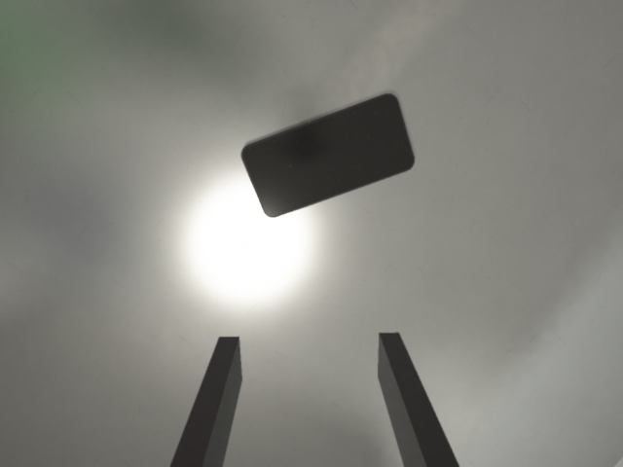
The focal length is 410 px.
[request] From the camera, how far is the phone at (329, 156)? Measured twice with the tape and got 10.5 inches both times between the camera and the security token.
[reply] 15.9 inches
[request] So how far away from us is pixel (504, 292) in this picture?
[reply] 18 inches
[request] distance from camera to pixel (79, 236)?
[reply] 16.9 inches
